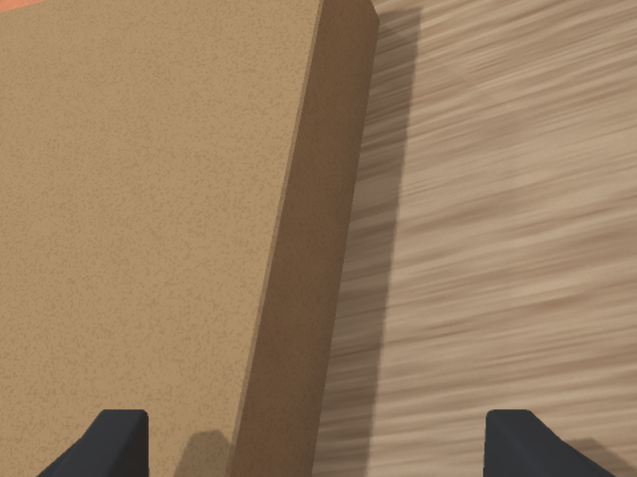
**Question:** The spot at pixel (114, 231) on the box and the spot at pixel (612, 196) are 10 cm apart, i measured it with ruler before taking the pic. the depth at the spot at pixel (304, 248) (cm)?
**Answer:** The camera is 11.6 cm from the spot at pixel (304, 248).

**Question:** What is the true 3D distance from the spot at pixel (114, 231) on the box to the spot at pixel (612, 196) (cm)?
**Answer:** From what you told me, 10 cm.

